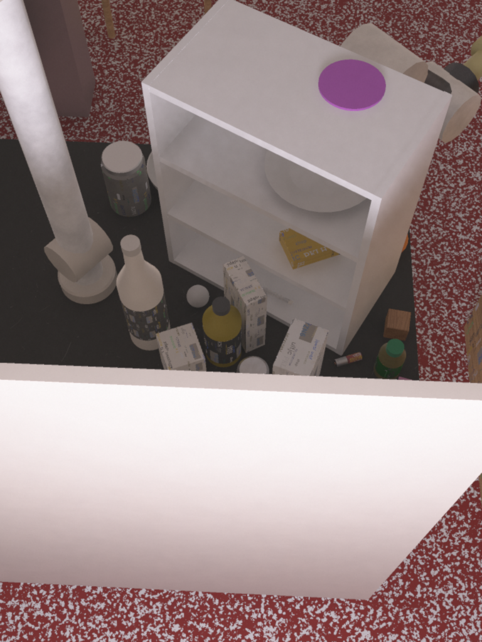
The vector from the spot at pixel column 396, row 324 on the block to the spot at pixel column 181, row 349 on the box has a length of 40.4 centimetres.
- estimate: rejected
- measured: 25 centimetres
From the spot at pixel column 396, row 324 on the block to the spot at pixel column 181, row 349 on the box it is 25 centimetres.
